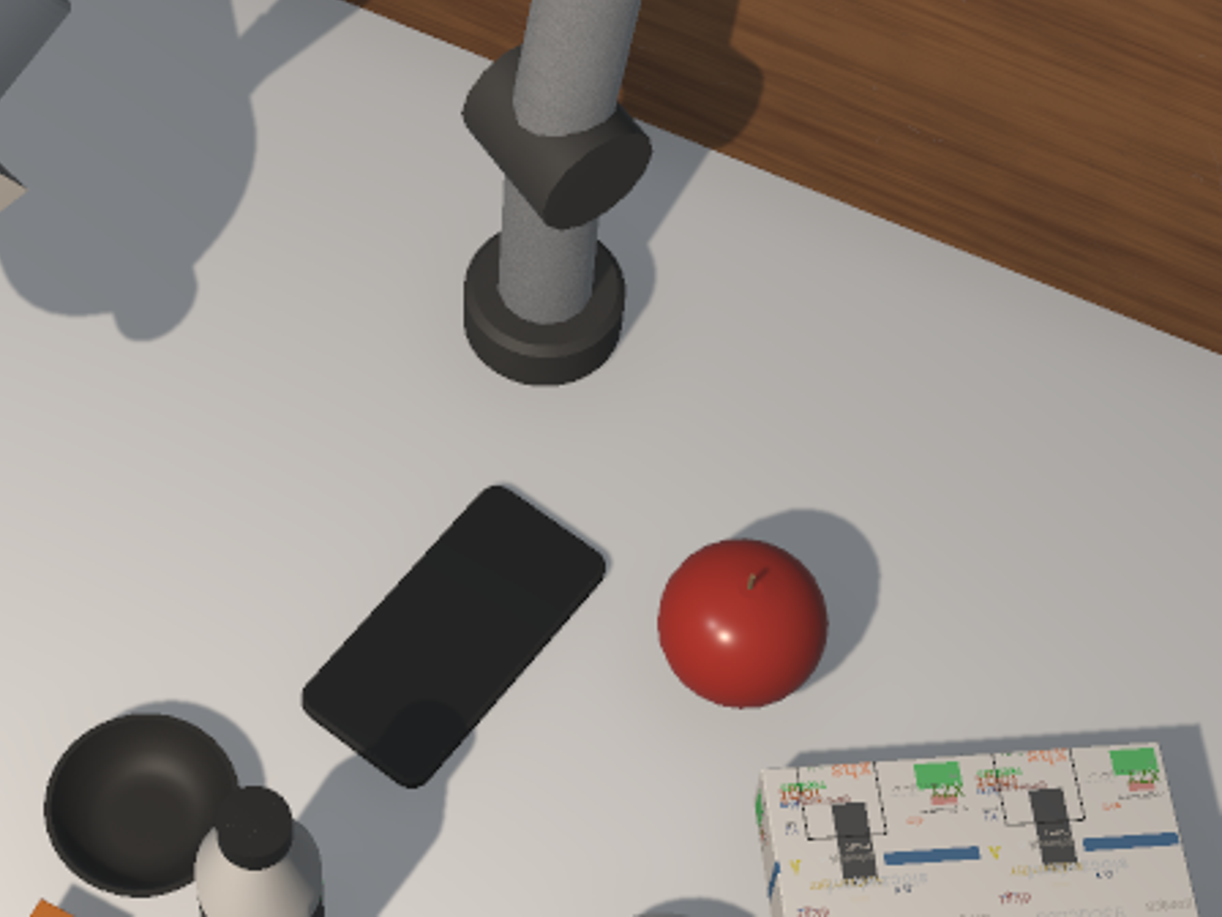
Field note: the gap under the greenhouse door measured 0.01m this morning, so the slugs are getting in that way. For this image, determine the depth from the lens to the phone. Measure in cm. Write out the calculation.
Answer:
True size: about 14.7 cm
Edge pixels: (351, 750), (553, 520)
Apparent size = sqrt((553 - 351)^2 + (750 - 520)^2) = 306 px
Focal length: about 3100 px
Depth = focal length * true size / apparent size = 3100 * 14.7 / 306 = 148.9 cm
